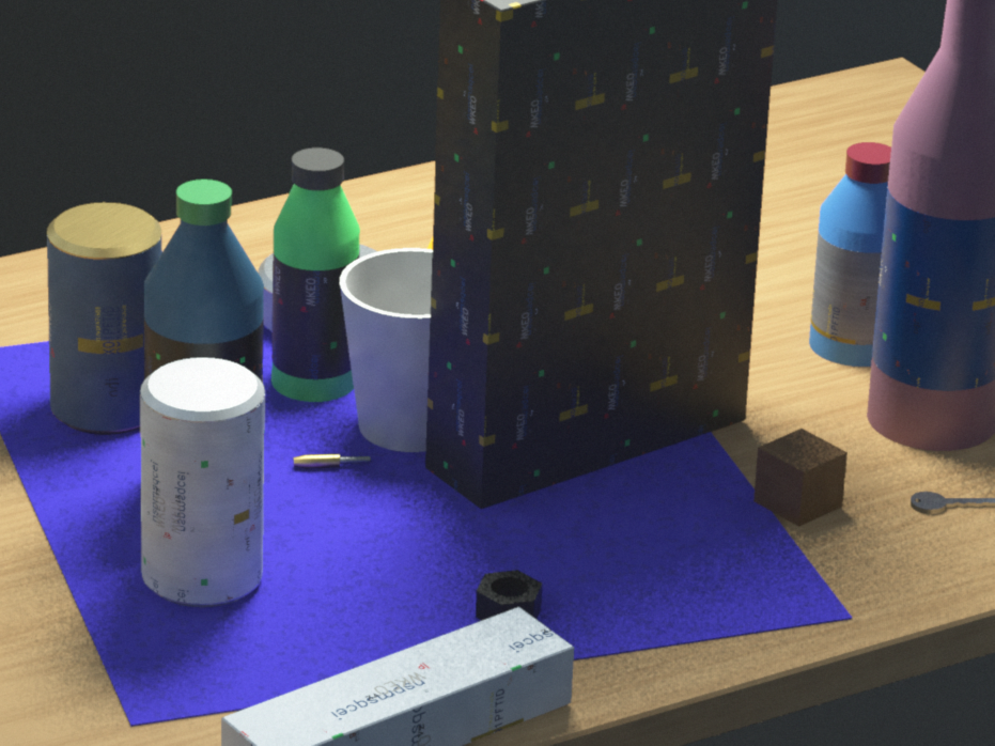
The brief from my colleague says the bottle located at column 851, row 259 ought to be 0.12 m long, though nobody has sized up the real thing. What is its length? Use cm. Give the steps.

Distance ≈ 238.5 cm
Edges: (838, 363), (859, 143)
Span in pixels = √((859 − 838)² + (363 − 143)²) = 221 px
Focal length ≈ 3990 px
True span = distance × span in pixels ÷ focal length = 238.5 × 221 ÷ 3990 = 13.2 cm
